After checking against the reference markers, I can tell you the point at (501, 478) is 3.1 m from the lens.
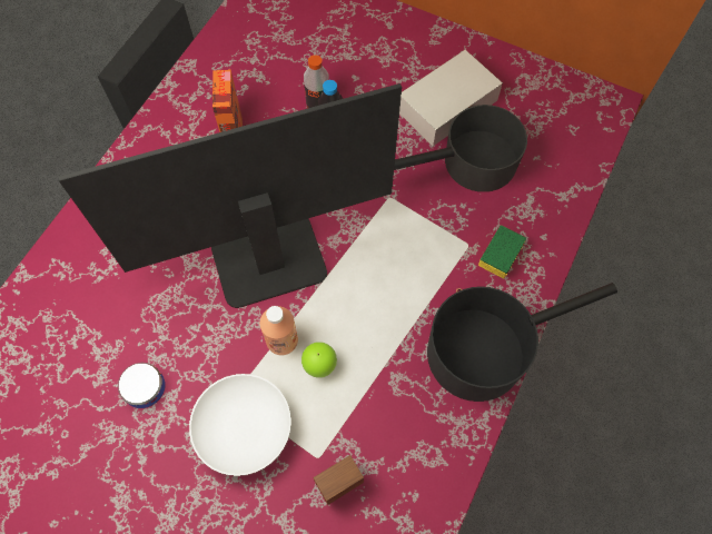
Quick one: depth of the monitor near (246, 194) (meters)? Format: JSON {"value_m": 1.72}
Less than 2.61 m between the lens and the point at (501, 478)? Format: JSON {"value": false}
